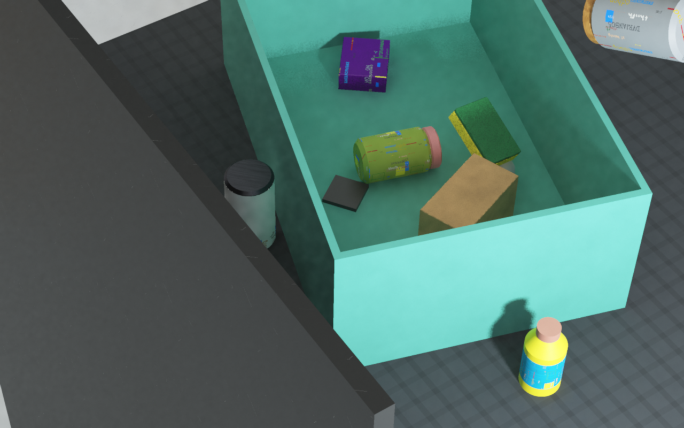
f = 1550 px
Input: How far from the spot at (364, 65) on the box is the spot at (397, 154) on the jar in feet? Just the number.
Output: 0.7
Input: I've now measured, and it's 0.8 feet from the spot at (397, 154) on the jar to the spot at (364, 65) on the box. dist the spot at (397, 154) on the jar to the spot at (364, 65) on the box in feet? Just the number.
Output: 0.8
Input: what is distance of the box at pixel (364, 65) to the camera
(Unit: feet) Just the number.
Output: 8.6
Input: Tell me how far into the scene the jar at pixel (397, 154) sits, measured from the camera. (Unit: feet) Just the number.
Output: 8
